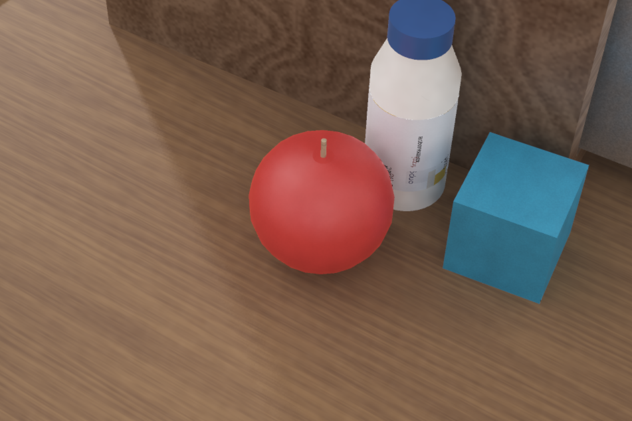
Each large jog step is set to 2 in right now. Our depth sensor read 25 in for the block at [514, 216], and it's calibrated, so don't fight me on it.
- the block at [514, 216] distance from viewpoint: 25 in.
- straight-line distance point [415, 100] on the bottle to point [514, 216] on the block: 3 in.
